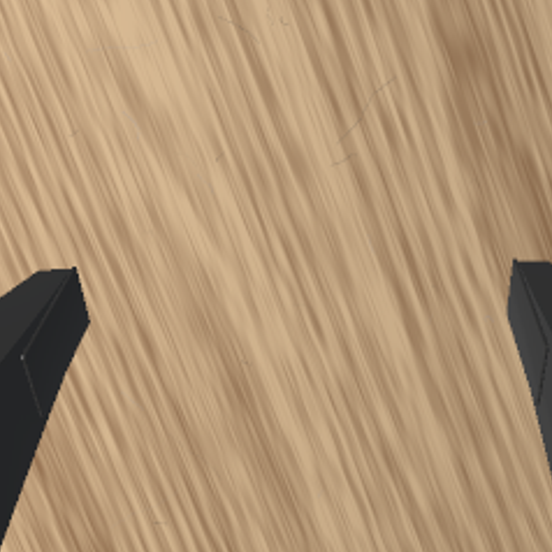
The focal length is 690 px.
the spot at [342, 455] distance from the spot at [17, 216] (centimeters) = 16.2
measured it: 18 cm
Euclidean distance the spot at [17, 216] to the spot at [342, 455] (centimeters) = 18
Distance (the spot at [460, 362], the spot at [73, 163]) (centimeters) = 19.2
